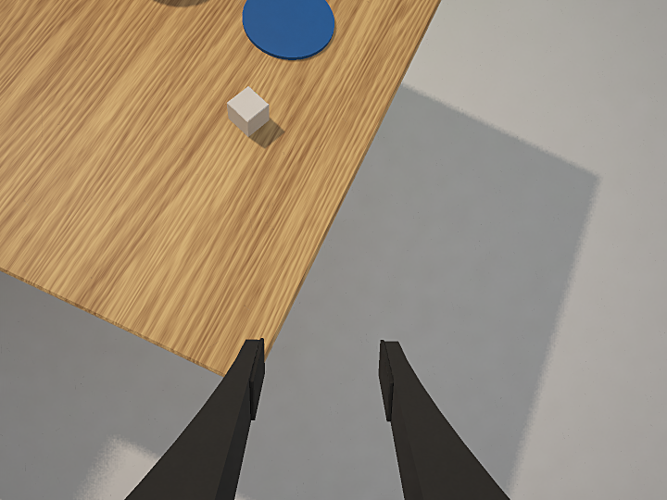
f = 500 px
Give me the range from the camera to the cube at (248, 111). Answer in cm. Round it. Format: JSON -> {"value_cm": 44}
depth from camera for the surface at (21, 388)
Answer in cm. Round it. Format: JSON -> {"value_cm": 109}
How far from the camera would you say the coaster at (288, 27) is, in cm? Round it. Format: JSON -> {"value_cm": 50}
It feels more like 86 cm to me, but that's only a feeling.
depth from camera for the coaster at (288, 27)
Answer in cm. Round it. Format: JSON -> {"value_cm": 50}
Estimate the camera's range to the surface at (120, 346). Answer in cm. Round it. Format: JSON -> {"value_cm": 114}
